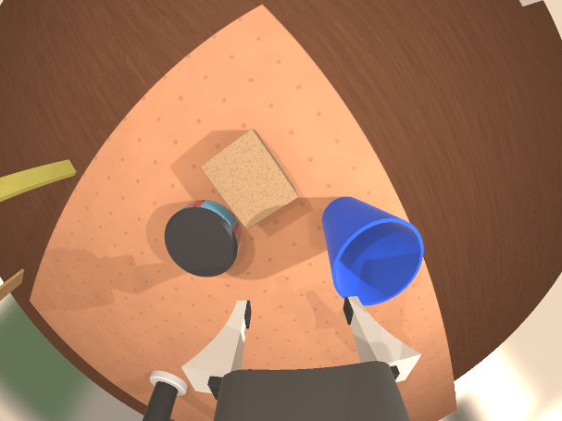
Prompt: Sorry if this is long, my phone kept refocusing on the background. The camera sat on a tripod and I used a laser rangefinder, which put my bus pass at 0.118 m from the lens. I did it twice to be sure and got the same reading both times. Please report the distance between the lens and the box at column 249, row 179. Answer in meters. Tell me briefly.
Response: Looks like 0.202 m.

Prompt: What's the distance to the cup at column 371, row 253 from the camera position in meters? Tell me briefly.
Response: 0.224 m.

